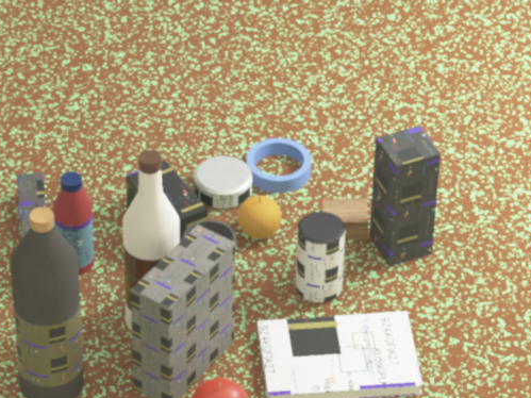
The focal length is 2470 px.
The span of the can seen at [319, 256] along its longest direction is 13 centimeters.
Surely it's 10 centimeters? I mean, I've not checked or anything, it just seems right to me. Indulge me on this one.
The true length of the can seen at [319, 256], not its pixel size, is 13 centimeters.
